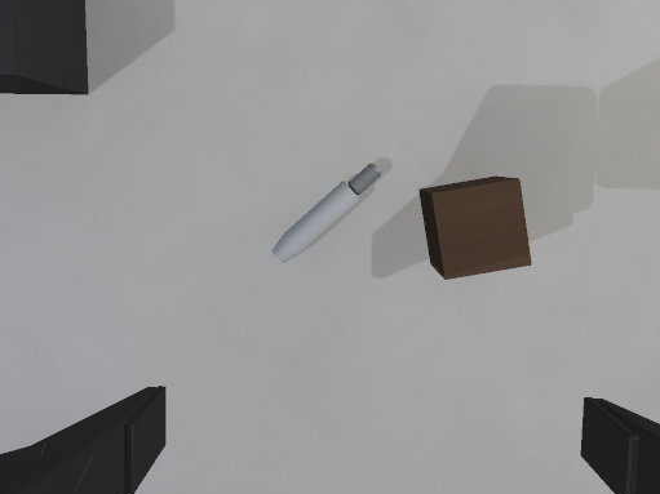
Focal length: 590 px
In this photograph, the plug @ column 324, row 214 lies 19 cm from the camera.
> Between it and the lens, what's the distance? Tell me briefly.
It's 19 cm away.
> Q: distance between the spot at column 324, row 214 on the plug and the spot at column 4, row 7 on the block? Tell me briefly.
Straight line: 10.4 cm.
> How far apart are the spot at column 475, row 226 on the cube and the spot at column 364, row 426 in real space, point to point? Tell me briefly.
I get 8.5 cm.
